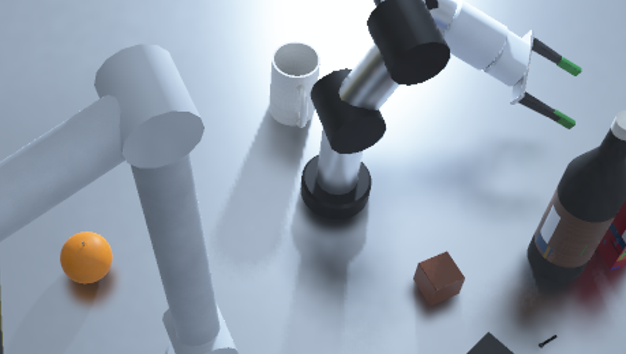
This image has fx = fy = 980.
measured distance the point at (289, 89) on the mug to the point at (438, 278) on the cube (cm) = 33.6
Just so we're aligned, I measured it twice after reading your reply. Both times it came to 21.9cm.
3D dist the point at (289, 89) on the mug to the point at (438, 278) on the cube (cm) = 21.9
